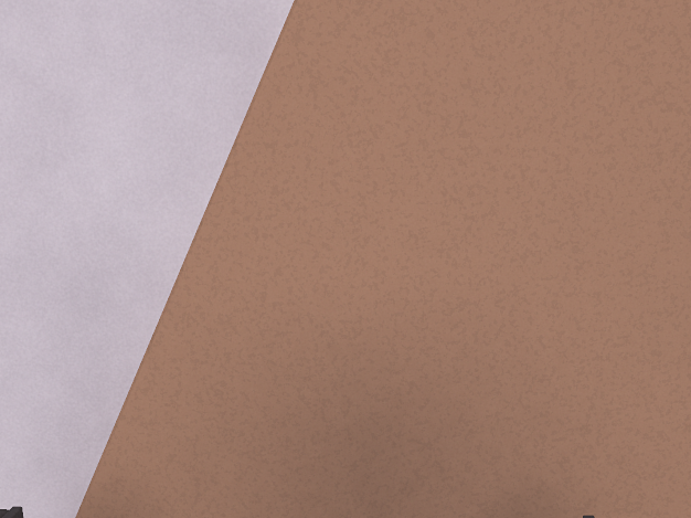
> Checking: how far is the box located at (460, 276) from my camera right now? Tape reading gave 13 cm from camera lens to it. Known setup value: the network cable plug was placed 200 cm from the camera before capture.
Depth: 13 cm.
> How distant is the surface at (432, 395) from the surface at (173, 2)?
I get 12 cm.
